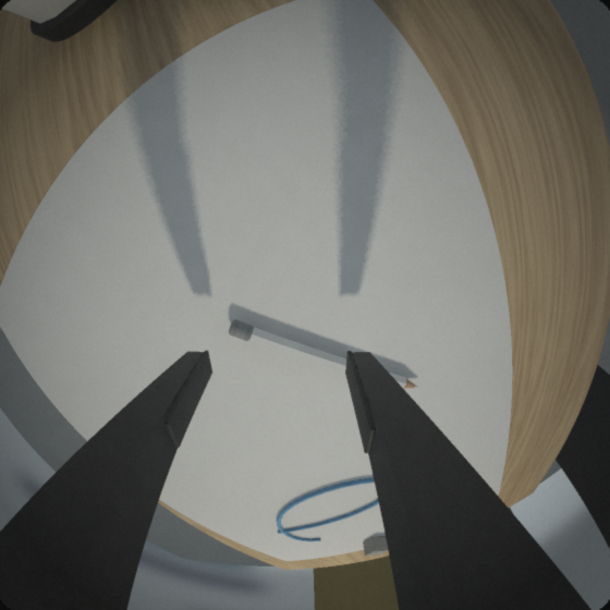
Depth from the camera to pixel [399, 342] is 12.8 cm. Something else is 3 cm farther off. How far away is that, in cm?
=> 15.8 cm
